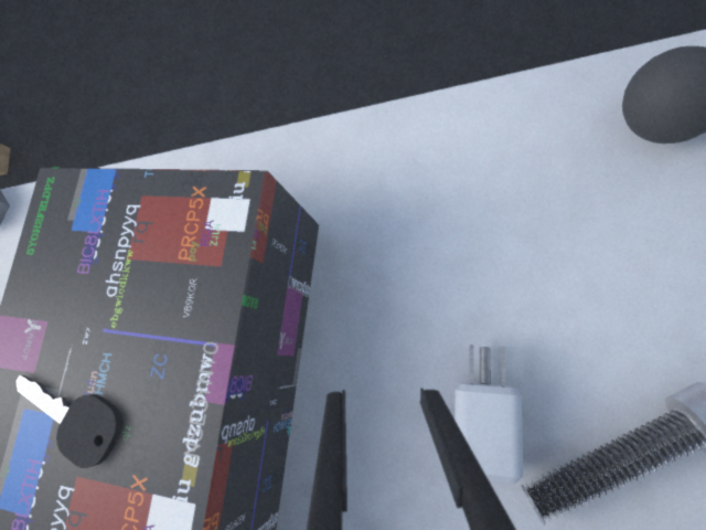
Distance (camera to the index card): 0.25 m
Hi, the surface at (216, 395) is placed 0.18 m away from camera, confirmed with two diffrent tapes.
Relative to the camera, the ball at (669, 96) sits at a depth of 0.207 m.
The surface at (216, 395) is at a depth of 0.18 m.
